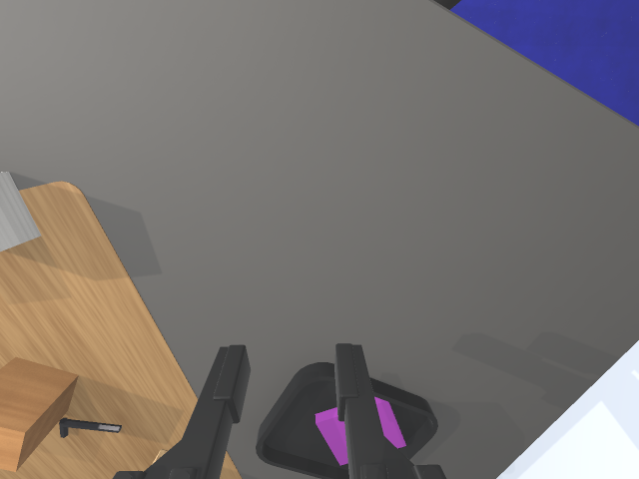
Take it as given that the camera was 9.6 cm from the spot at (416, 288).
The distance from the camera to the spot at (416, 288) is 9.6 cm.
